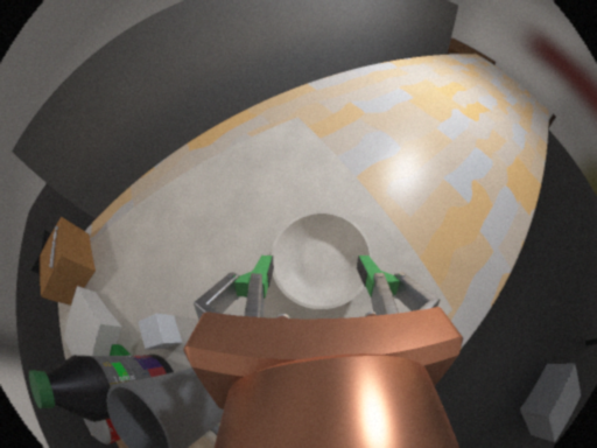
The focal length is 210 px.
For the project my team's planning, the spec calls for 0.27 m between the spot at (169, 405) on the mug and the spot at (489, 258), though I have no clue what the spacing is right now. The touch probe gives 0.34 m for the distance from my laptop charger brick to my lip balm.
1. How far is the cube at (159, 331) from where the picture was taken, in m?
0.166 m
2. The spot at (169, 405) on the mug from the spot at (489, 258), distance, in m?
0.364 m
